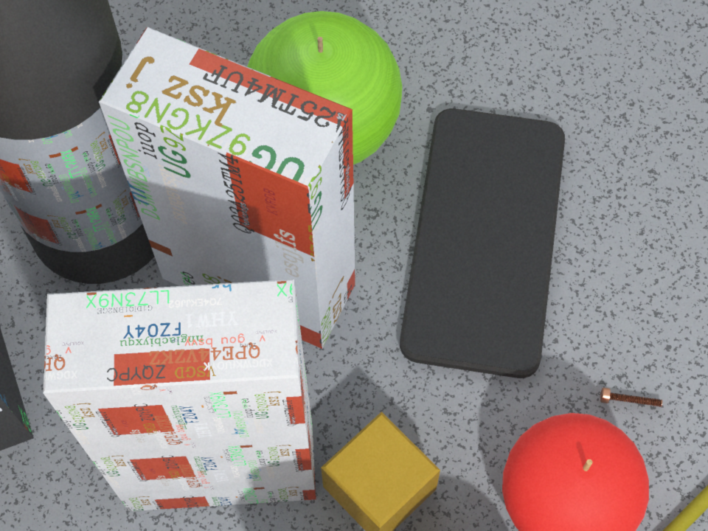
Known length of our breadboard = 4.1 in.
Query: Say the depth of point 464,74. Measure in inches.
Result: about 28 in
